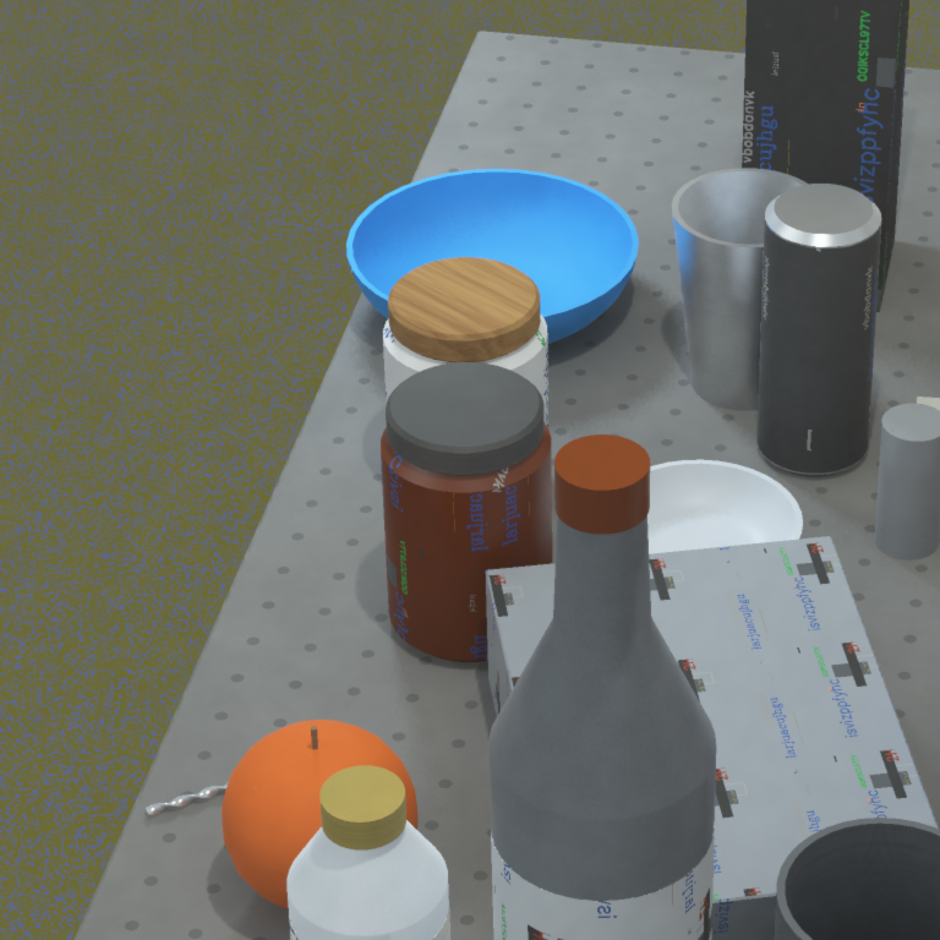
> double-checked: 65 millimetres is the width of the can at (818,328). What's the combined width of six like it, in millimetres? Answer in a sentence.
That would be 390 millimetres.
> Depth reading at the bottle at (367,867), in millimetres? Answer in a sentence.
The distance between the lens and the bottle at (367,867) is 1390 millimetres.
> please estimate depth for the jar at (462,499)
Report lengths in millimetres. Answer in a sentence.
The scene depth at the jar at (462,499) is 1657 millimetres.
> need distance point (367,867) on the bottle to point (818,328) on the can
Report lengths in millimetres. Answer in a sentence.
Taking depth into account, point (367,867) on the bottle and point (818,328) on the can are 537 millimetres apart.
